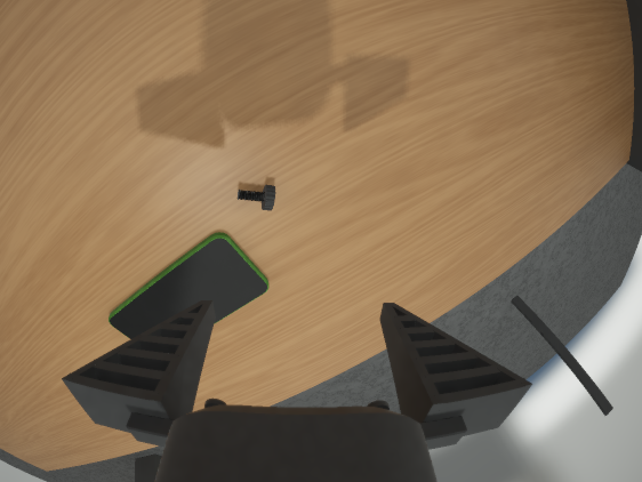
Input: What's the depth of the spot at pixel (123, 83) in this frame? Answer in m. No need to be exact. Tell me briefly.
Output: Somewhere near 0.15 meters.
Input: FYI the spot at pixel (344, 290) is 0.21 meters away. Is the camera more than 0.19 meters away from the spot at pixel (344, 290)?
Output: yes
